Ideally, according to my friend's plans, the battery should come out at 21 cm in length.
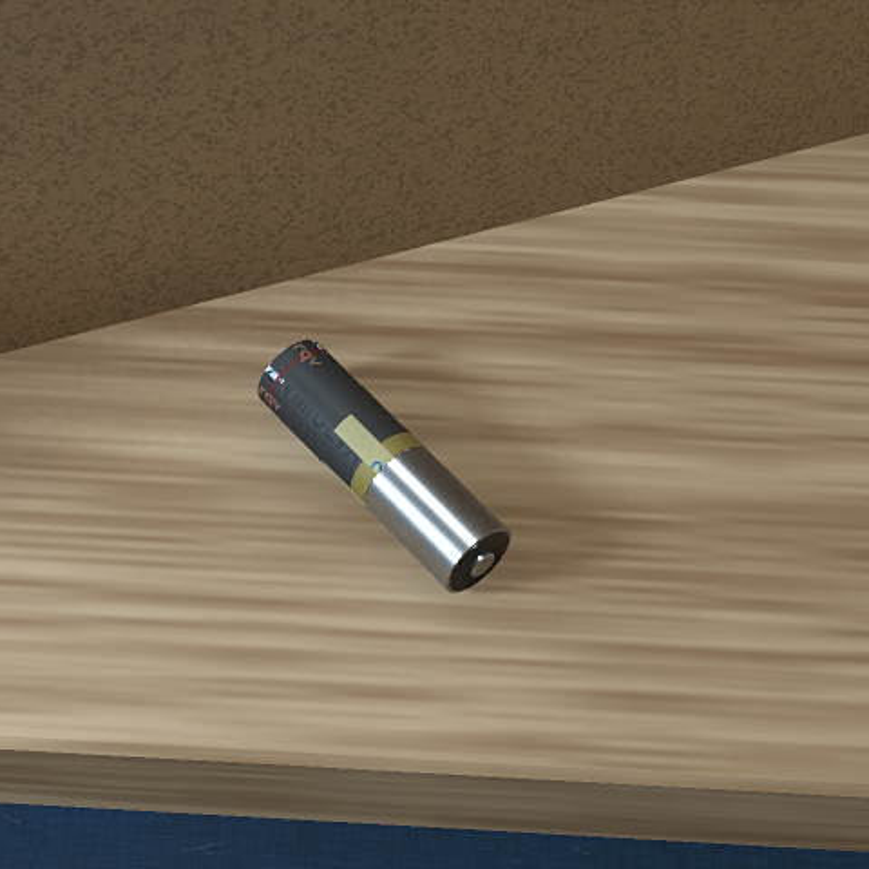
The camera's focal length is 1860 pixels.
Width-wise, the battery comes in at 2 cm.
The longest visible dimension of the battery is 7 cm.
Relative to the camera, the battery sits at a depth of 40 cm.
